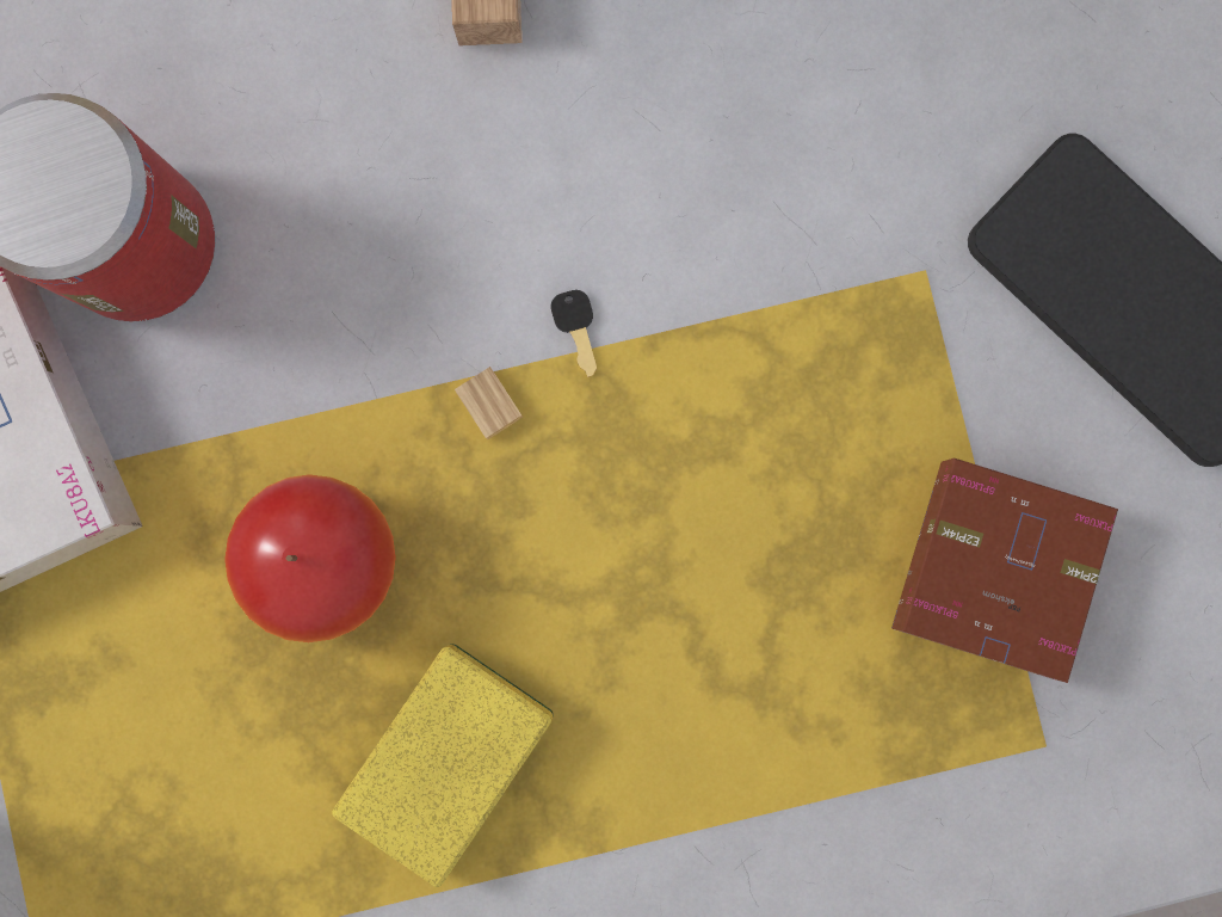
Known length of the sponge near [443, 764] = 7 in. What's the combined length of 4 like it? 28 in
